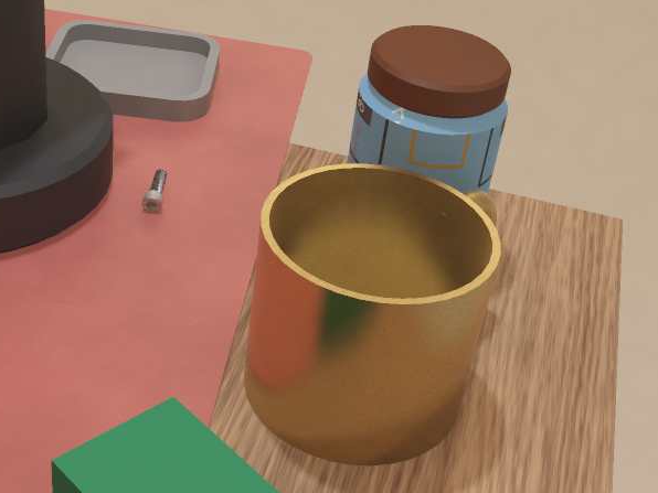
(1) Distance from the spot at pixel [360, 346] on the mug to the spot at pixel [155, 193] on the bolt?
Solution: Approximately 178 mm.
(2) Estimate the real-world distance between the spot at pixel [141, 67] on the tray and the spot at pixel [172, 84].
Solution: My estimate is 25 mm.
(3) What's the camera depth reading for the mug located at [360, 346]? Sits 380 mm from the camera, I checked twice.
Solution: 380 mm, as you mentioned.
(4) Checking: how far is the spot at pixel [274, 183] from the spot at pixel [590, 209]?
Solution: I get 1821 mm.
